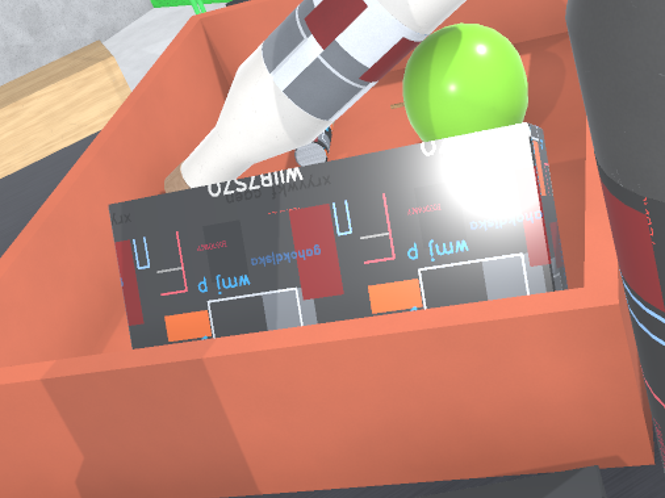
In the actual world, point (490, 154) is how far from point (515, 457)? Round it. Approximately 0.11 meters.
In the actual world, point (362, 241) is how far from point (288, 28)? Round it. Approximately 0.19 meters.
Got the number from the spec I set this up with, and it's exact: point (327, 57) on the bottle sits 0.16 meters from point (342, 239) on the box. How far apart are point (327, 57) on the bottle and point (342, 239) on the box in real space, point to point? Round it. 0.16 meters.
